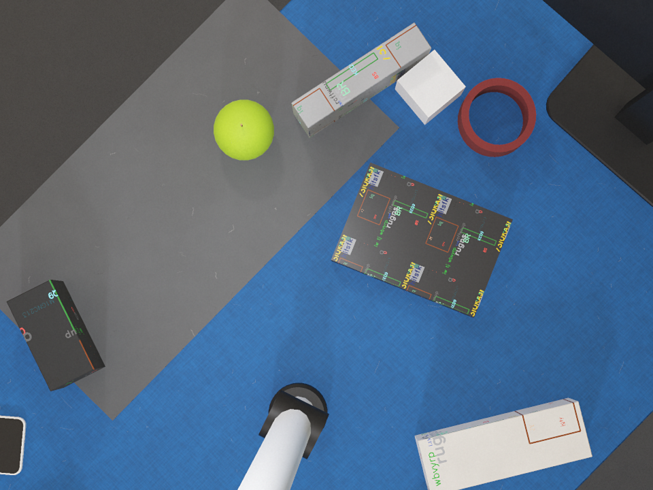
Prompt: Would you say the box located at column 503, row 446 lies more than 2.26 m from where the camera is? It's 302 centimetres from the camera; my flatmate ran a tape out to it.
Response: yep

